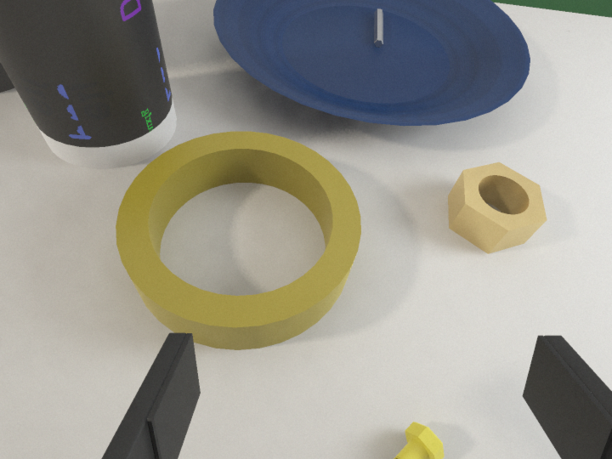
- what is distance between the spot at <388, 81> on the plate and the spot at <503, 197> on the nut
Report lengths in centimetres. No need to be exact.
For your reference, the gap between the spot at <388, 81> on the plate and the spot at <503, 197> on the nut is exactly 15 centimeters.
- Straight line: 15 centimeters.
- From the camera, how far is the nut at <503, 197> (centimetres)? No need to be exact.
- 29 centimeters.
